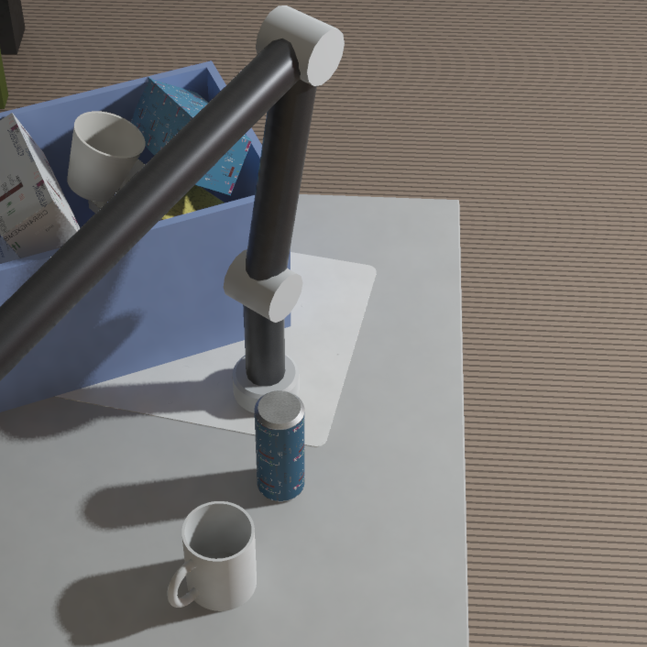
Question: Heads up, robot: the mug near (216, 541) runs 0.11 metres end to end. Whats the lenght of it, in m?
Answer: 0.11 metres

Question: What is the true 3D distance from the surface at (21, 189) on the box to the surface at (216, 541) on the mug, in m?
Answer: 0.43 metres

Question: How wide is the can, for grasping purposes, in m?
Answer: 0.05 metres

